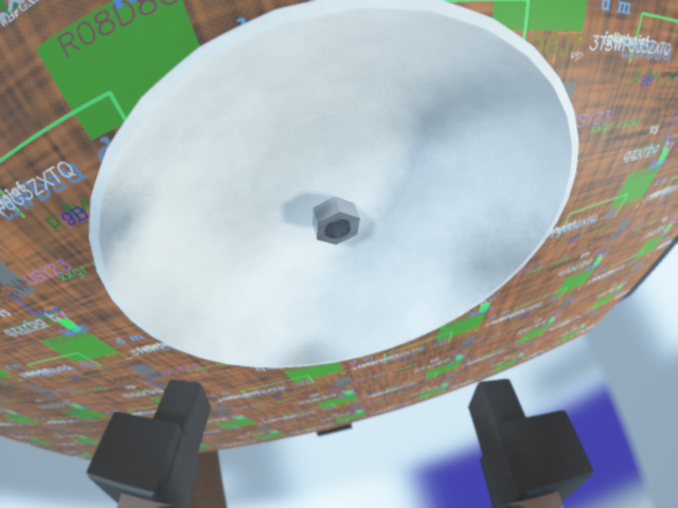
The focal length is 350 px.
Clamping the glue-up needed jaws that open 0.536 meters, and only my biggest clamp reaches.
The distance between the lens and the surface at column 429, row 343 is 0.359 meters.
